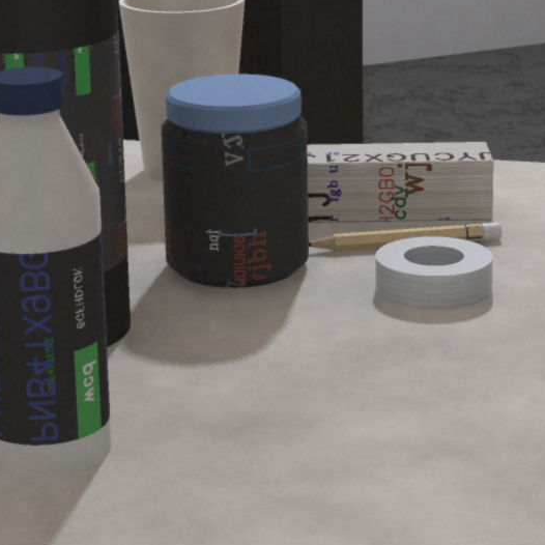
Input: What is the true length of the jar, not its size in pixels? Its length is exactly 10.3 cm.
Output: 10.3 cm
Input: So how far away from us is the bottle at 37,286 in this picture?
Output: 67.5 cm
